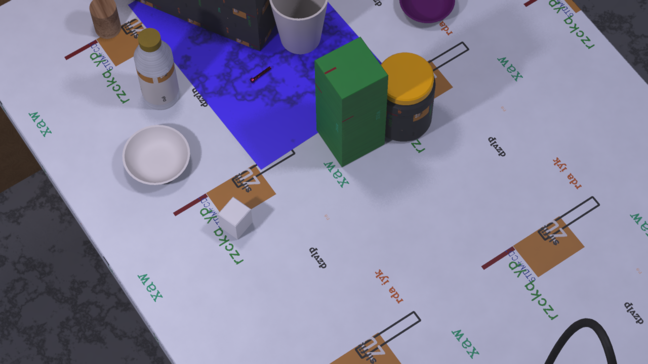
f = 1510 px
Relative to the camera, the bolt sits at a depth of 214 centimeters.
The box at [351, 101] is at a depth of 192 centimeters.
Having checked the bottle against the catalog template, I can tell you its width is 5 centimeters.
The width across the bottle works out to 5 centimeters.
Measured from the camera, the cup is 204 centimeters away.
